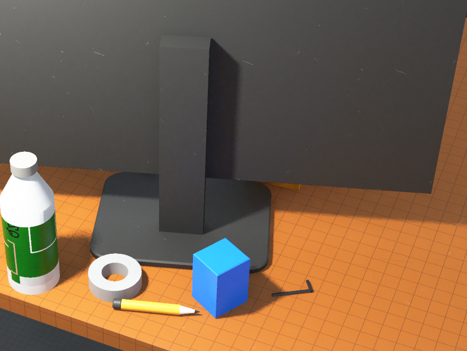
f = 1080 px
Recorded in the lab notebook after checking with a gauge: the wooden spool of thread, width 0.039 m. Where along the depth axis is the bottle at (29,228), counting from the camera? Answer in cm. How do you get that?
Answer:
Actual size ≈ 6.1 cm
Opposite edges: (2, 225), (55, 220)
Size in the image = √((55 - 2)² + (225 - 220)²) = 53 px
Depth = focal length · actual size / size in the image = 1080 · 6.1 / 53 = 124.3 cm
